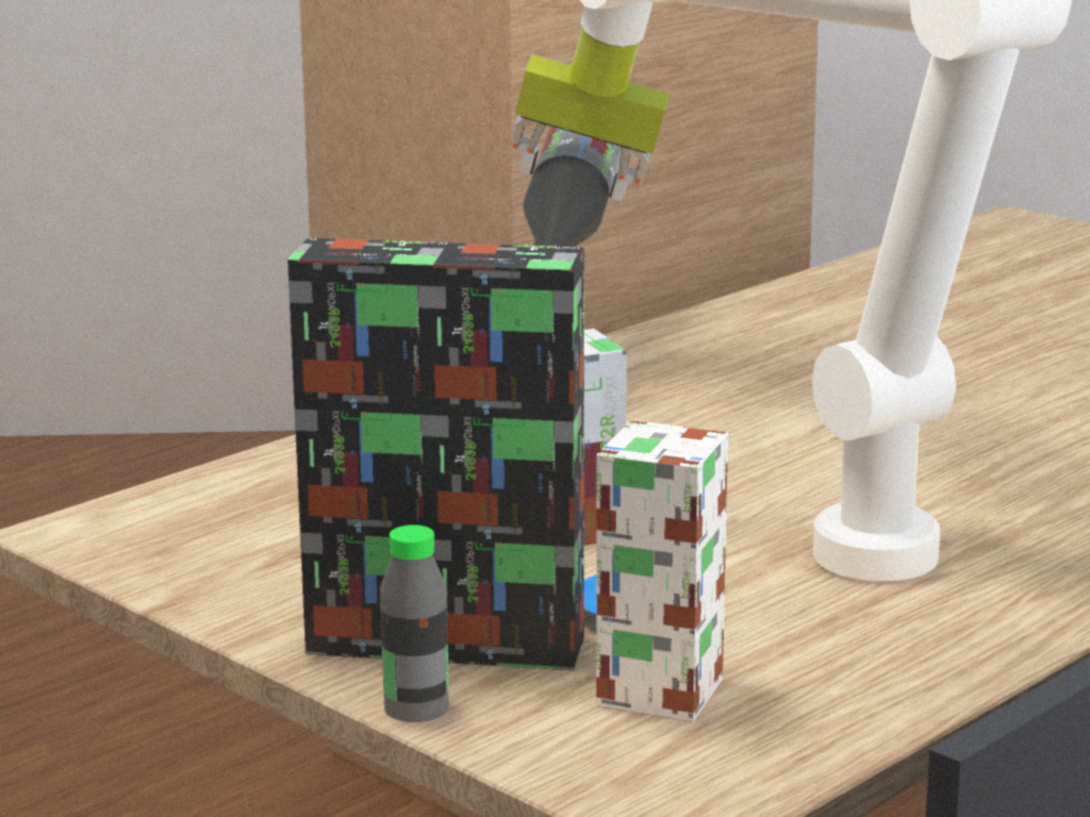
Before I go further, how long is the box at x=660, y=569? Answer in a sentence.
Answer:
The span of the box at x=660, y=569 along its longest direction is 0.2m.
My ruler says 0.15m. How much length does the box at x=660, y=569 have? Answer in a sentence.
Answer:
The true length of the box at x=660, y=569, not its pixel size, is 0.15m.
